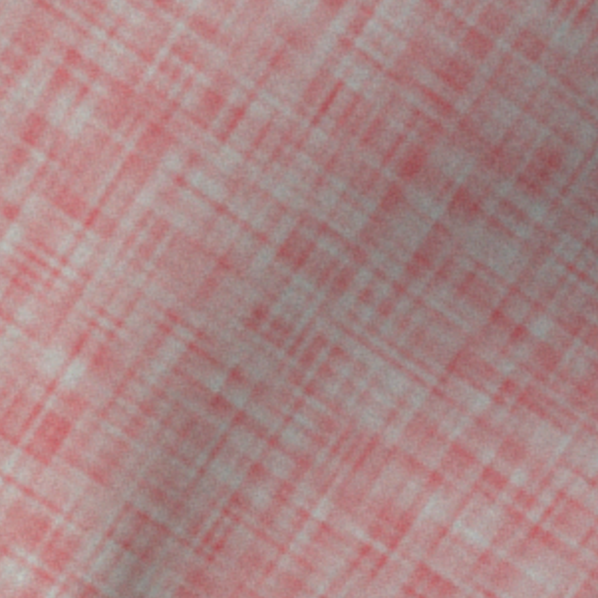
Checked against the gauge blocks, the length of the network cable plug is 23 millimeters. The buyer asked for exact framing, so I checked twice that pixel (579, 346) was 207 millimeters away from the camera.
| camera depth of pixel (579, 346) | 207 millimeters |
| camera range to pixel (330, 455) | 203 millimeters |
